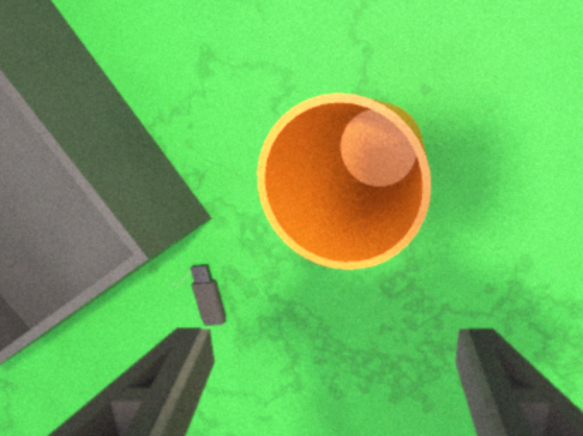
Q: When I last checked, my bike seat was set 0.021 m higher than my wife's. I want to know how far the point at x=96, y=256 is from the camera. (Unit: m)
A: 0.376 m
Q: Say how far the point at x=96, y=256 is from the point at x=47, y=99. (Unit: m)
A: 0.129 m
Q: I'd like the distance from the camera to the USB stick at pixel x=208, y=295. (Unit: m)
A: 0.35 m
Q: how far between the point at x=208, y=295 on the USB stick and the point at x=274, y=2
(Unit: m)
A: 0.185 m
